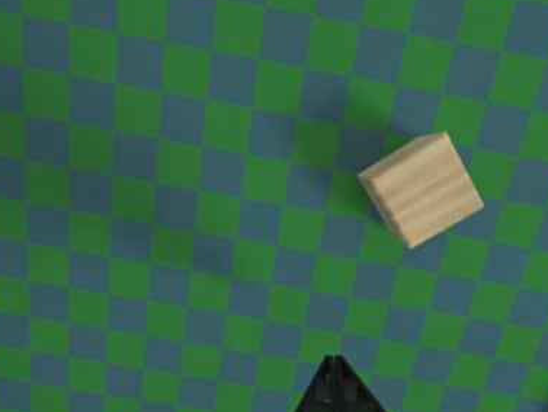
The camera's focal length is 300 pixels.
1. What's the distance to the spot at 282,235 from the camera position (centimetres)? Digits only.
14
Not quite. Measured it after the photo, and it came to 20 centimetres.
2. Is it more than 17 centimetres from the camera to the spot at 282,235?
yes
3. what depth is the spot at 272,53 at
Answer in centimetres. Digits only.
18
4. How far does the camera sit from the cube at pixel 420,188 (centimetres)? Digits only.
14
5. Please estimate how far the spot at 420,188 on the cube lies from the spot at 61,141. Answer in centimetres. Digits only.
22
